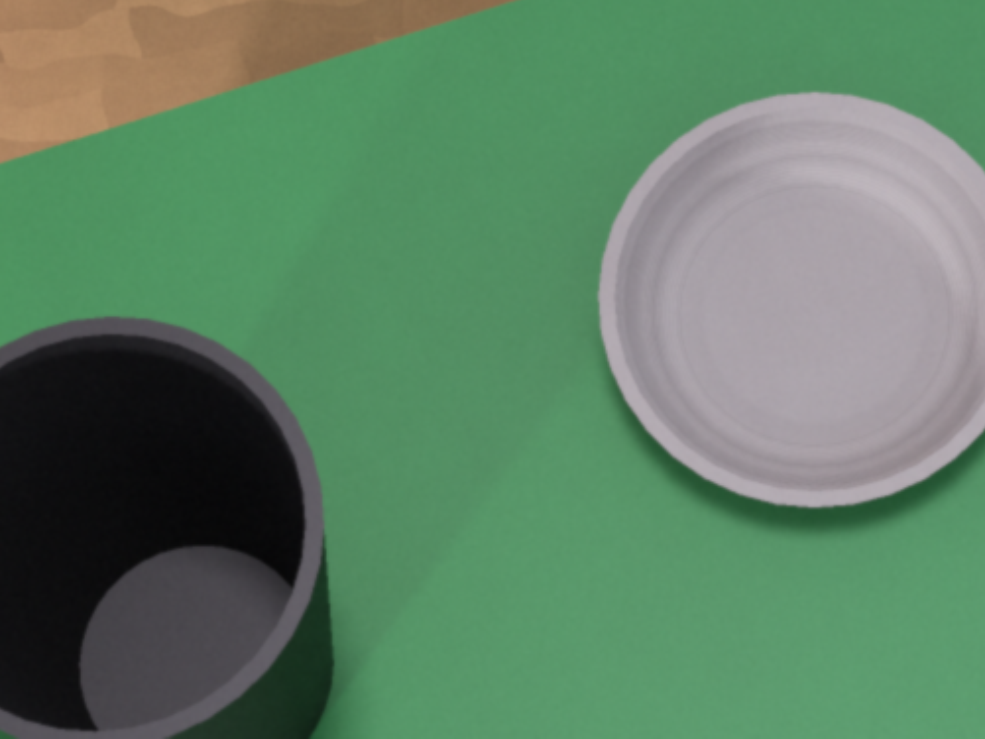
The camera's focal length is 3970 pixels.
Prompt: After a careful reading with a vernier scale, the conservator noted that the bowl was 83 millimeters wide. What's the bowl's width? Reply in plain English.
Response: No need to estimate: it's 83 millimeters.

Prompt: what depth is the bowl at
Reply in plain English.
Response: The camera is 783 millimeters from the bowl.

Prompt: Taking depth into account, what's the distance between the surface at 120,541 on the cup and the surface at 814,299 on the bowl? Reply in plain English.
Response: Straight line: 143 millimeters.

